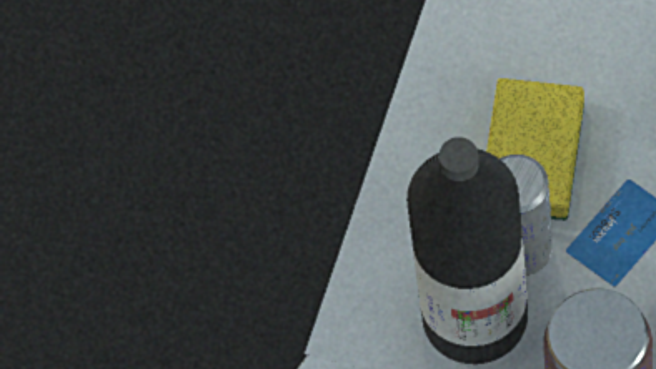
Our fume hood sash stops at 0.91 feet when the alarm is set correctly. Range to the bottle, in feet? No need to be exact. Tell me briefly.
Maybe 11 feet.
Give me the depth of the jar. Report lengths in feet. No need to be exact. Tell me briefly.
I'd estimate 11 feet.
